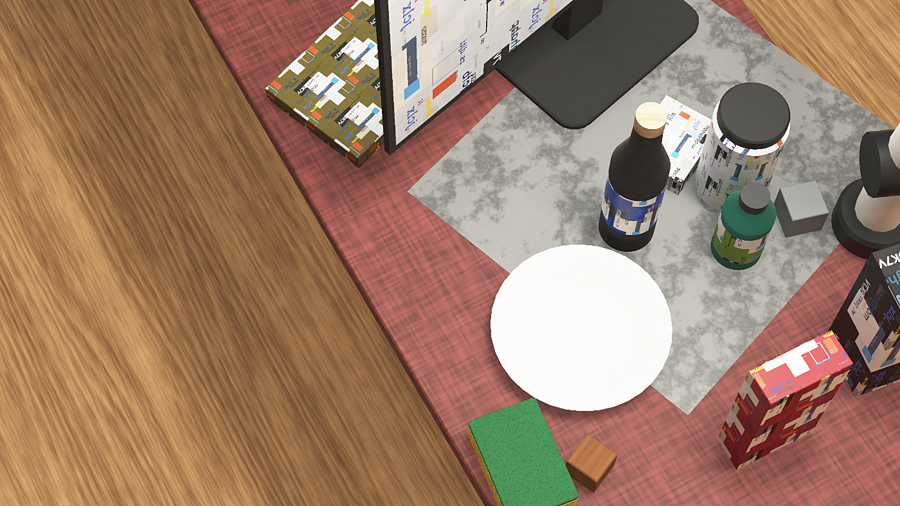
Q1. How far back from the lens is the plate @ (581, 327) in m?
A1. Close to 1.64 meters.

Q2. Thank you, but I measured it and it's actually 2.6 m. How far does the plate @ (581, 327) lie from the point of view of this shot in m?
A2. That's given as 2.6 meters.

